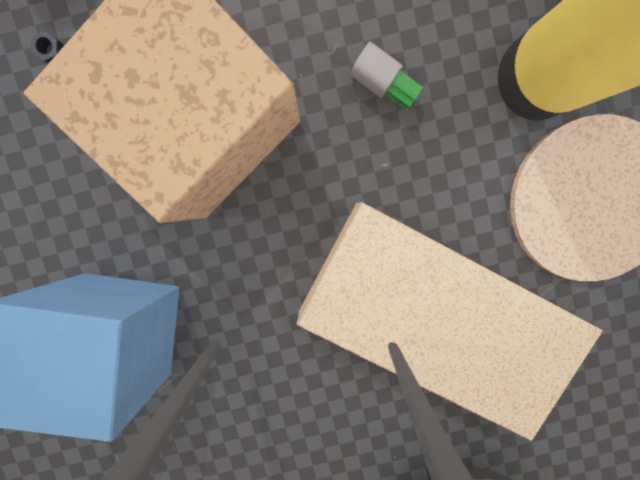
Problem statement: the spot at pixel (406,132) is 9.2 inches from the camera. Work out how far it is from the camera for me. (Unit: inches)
9.2
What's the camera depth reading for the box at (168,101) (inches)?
6.2
